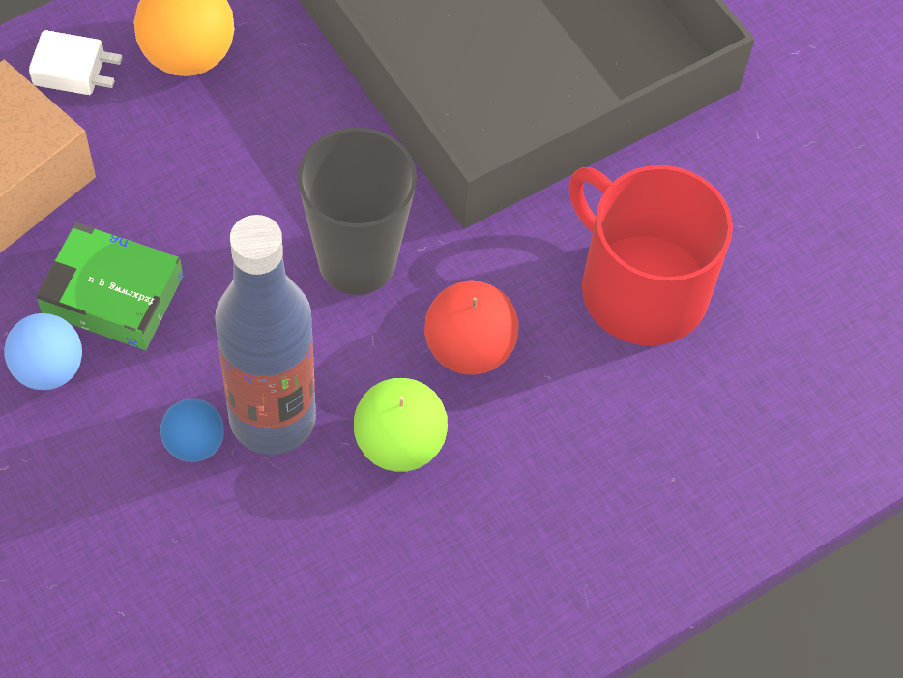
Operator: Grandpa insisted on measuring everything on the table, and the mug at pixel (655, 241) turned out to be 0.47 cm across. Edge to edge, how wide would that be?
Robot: About 9.7 cm, going by the photo. Is 0.47 cm a typo?
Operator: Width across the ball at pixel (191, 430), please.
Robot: 4.2 cm.
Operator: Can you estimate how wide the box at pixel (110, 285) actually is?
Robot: 8.5 cm.
